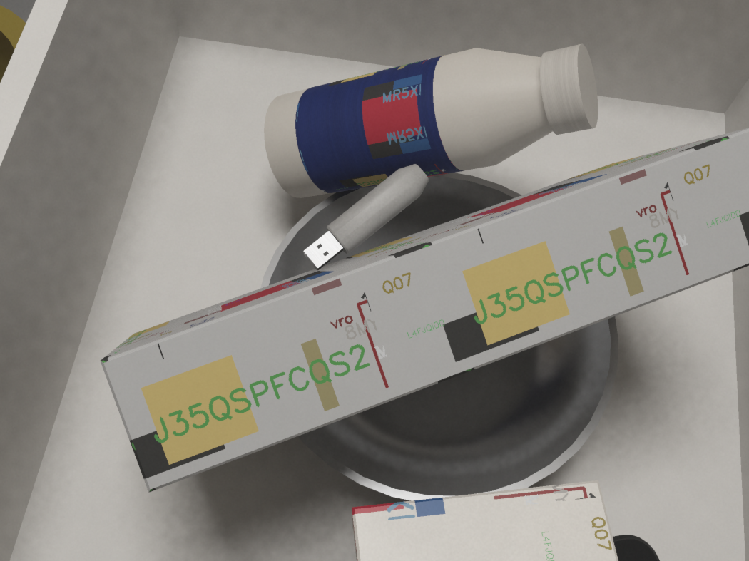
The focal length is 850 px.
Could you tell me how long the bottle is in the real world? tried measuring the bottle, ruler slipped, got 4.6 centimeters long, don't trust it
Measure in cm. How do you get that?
Depth: about 32.6 cm
Edge pixels: (268, 156), (595, 81)
Apparent span = sqrt((595 - 268)^2 + (156 - 81)^2) = 335 px
Physical span = depth * apparent span / focal length = 32.6 * 335 / 850 = 12.8 cm
